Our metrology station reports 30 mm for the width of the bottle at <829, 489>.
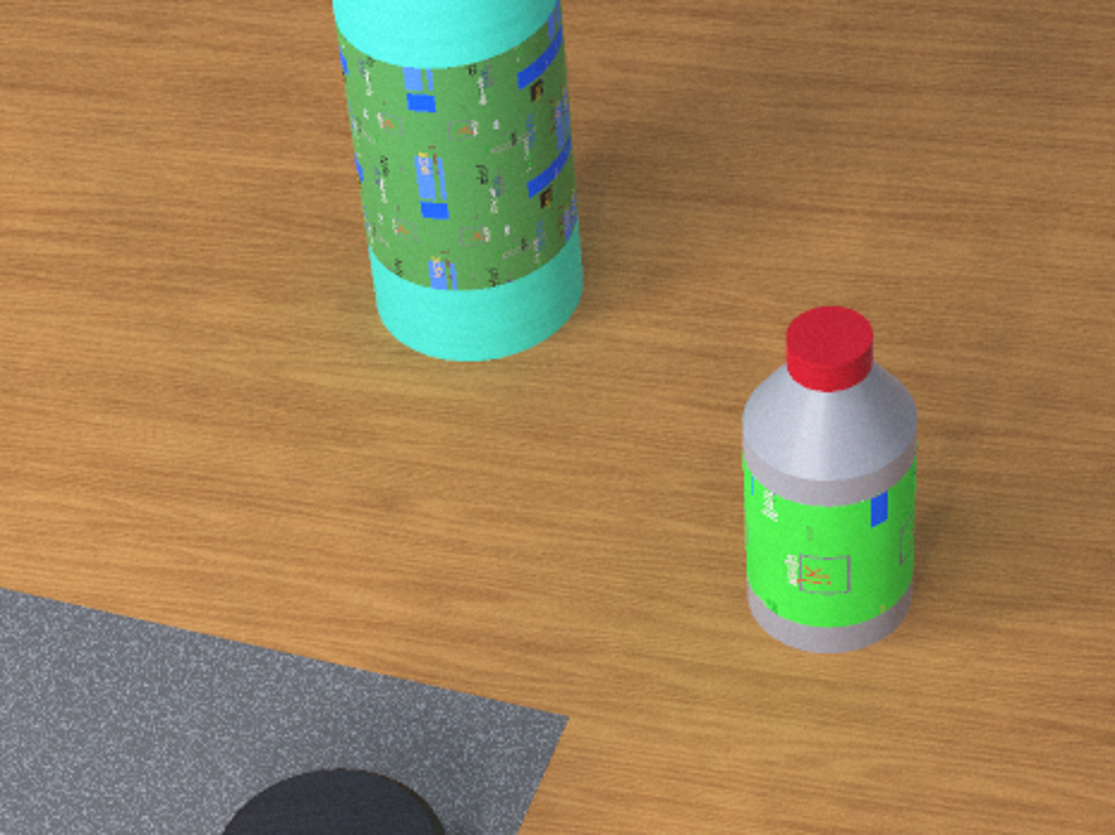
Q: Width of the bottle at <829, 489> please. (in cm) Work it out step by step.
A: Real size ≈ 3.0 cm (your figure)
No estimate is needed, so the answer is 3.0 cm.
